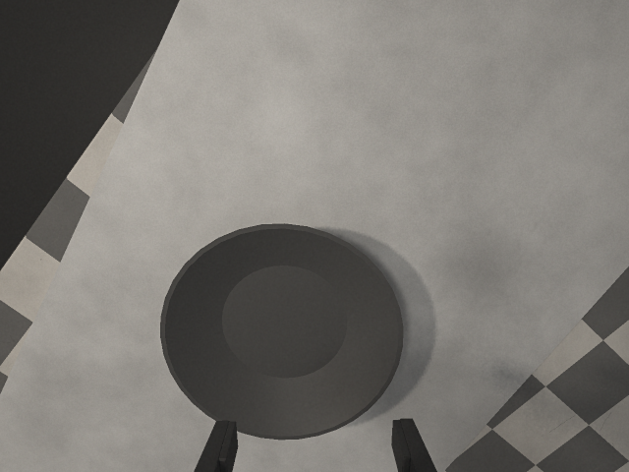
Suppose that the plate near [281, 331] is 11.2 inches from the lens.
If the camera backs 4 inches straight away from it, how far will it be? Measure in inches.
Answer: 15.2 inches
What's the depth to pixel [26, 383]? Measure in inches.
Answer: About 11.9 inches
